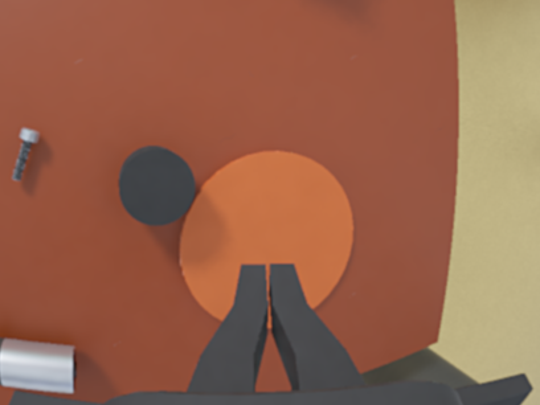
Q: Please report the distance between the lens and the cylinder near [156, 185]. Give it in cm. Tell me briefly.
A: The cylinder near [156, 185] sits 16.7 centimeters from the camera.
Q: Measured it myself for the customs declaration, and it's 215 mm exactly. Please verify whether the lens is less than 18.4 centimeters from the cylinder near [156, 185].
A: nope
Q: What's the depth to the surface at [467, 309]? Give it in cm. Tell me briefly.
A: Relative to the camera, the surface at [467, 309] sits at a depth of 166.2 centimeters.
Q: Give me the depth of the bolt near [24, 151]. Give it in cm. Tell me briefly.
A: Seen from the camera, the bolt near [24, 151] lies at a depth of 20.2 centimeters.
